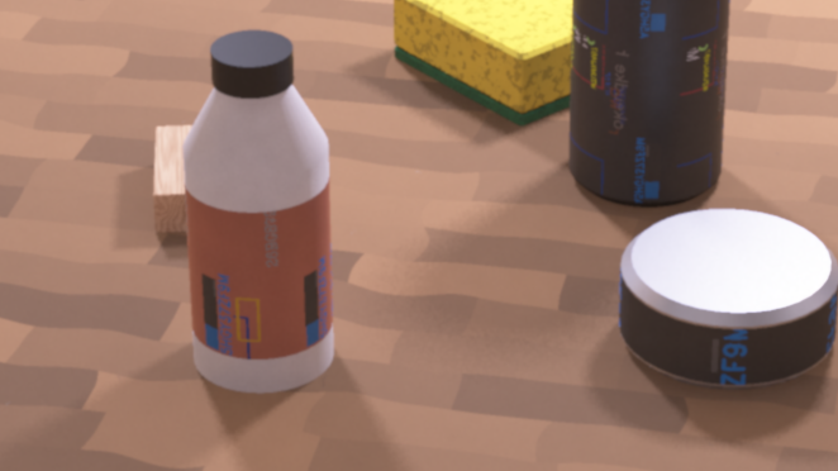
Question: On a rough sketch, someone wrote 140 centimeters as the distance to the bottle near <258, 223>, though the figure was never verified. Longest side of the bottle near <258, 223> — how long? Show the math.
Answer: Distance from the camera: about 105.5 cm
Edge pixels: (251, 30), (263, 391)
Apparent size = sqrt((263 - 251)^2 + (391 - 30)^2) = 361 px
Focal length: about 2840 px
Real size = distance from the camera * apparent size / focal length = 105.5 * 361 / 2840 = 13.4 cm
